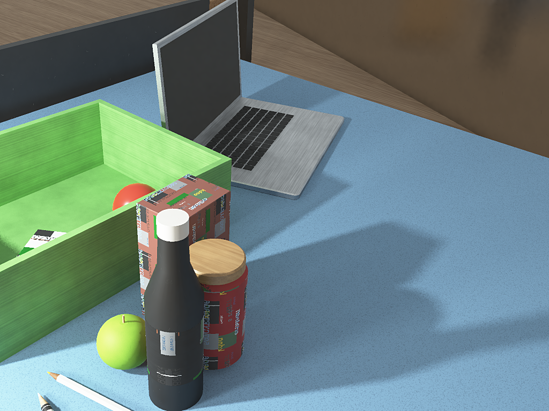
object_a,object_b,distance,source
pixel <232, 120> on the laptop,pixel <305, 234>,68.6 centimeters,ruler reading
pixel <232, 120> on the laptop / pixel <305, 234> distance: 68.6 centimeters
